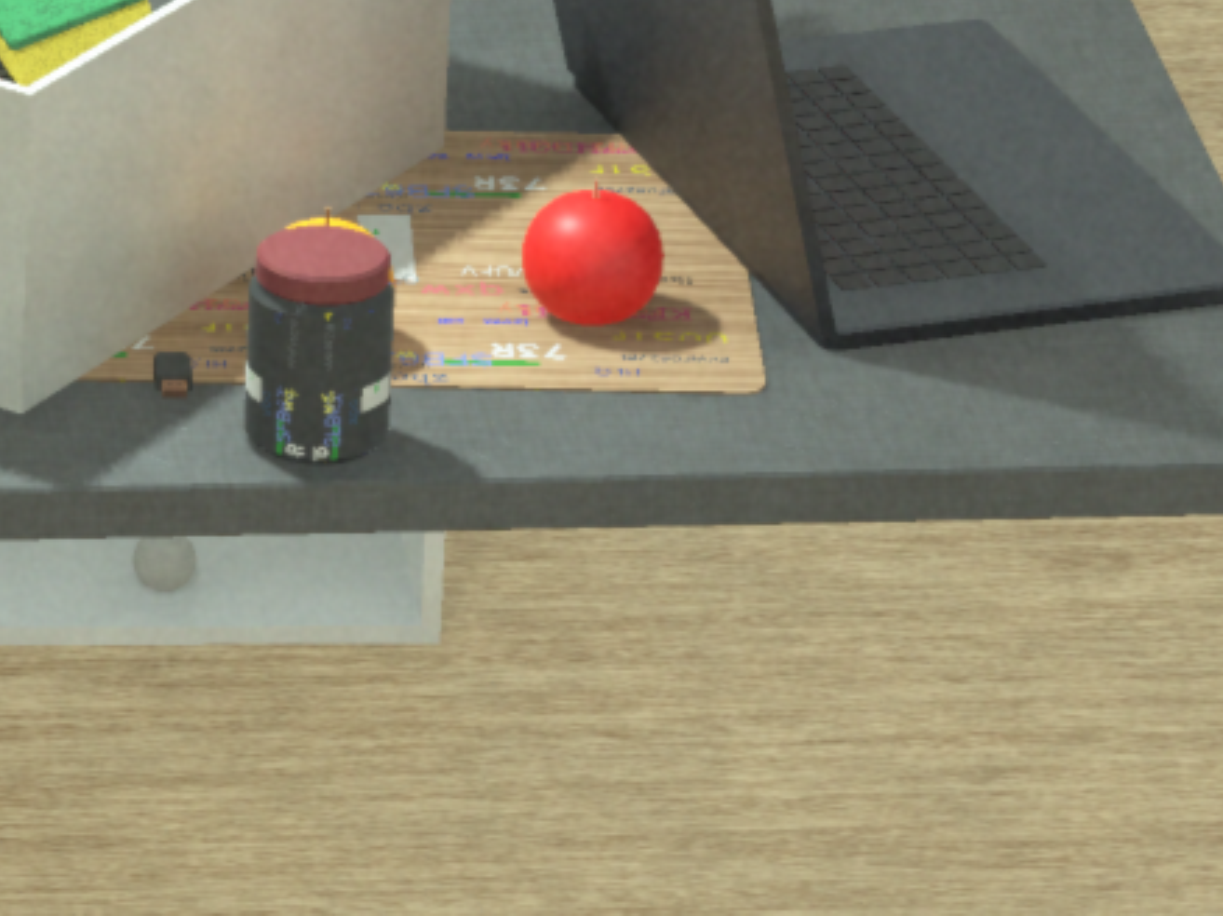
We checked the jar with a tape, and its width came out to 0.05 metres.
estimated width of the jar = 0.05 metres
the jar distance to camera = 3.67 metres
